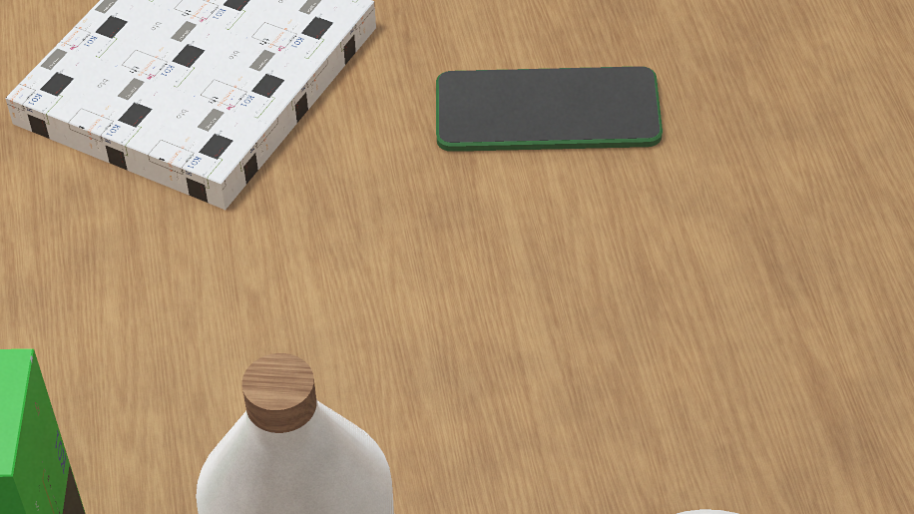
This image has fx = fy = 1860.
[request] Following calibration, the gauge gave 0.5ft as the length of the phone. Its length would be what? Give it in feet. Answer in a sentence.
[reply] Along its longest axis, the phone measures 0.5ft.
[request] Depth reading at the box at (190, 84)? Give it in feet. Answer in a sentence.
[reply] Relative to the camera, the box at (190, 84) sits at a depth of 4.2ft.
